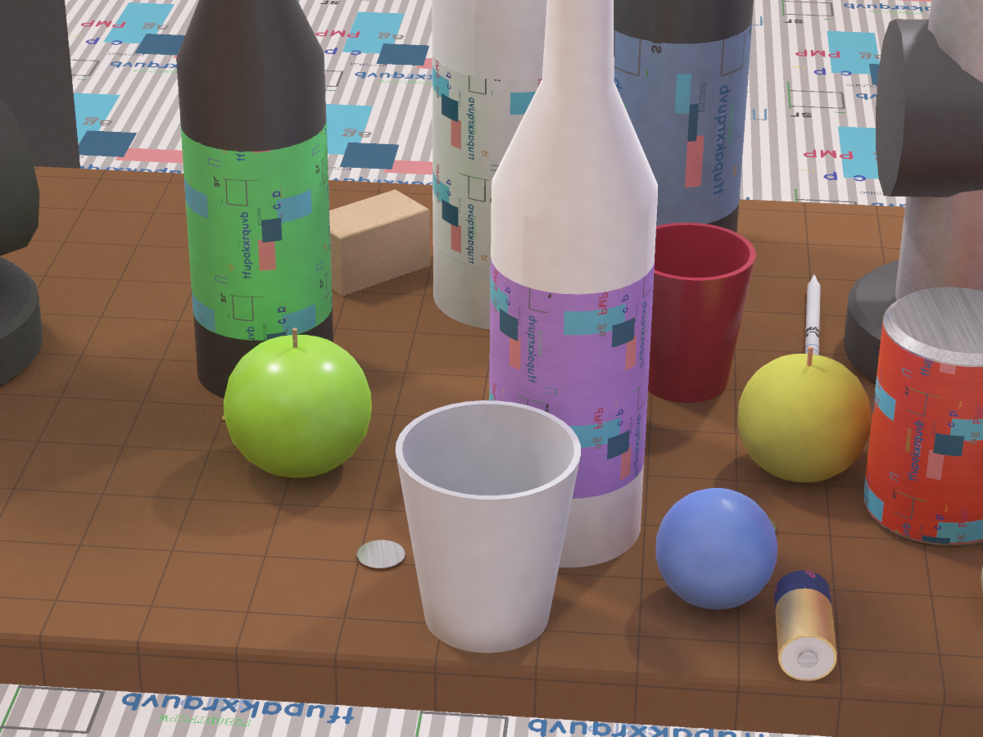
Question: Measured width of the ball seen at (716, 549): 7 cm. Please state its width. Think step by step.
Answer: Physical size: about 7.0 cm, as given
Answer: 7.0 cm
